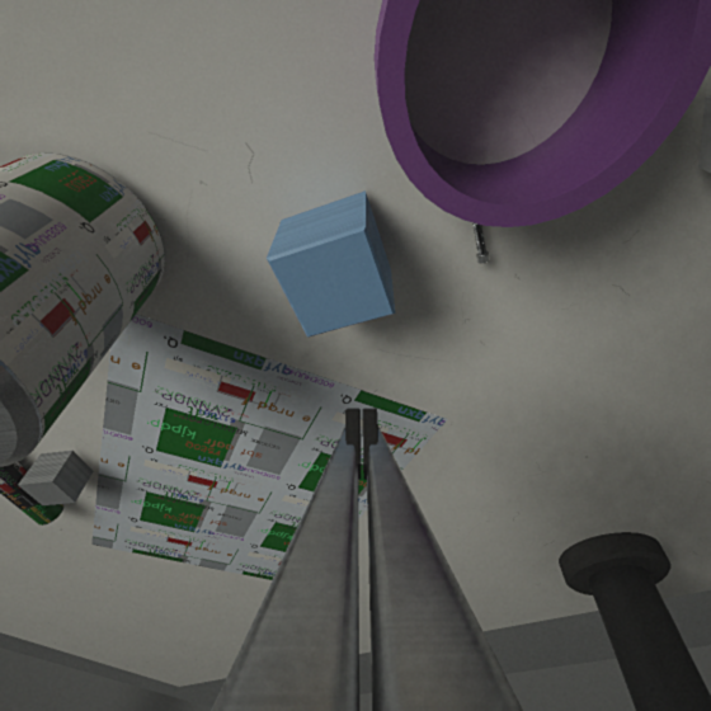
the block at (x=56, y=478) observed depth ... 289 millimeters
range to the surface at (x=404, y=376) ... 254 millimeters
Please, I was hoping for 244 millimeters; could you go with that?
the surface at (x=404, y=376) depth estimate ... 254 millimeters
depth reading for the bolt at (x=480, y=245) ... 194 millimeters
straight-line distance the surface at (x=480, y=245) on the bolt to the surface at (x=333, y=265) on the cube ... 76 millimeters
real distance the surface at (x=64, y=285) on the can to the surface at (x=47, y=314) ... 13 millimeters
